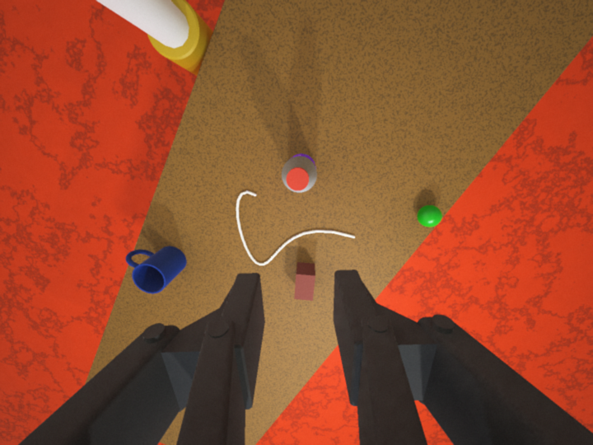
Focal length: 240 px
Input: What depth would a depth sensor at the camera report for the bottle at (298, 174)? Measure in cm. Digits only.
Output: 31
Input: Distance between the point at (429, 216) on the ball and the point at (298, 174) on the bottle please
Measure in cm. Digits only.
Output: 28.3
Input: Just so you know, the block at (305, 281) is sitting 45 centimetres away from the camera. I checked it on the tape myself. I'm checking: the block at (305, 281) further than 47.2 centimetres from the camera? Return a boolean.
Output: false
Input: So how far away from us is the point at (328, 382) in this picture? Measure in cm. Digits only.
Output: 136.2
